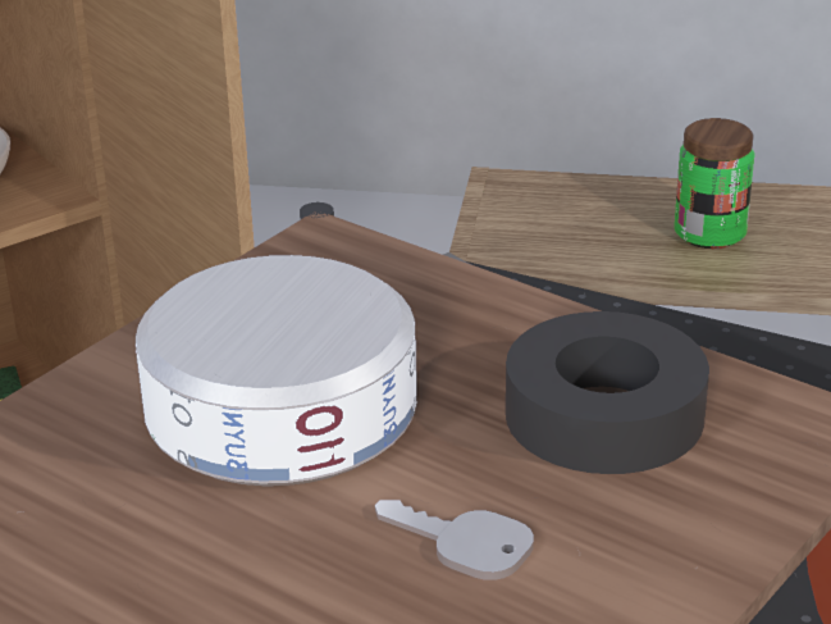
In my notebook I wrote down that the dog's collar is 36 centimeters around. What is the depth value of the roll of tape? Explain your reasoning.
Real size ≈ 6.0 cm
Opposite edges: (506, 392), (706, 392)
Apparent size = 706 − 506 = 200 px
Focal length ≈ 1740 px
Depth = focal length × real size / apparent size = 1740 × 6.0 / 200 = 52.2 cm
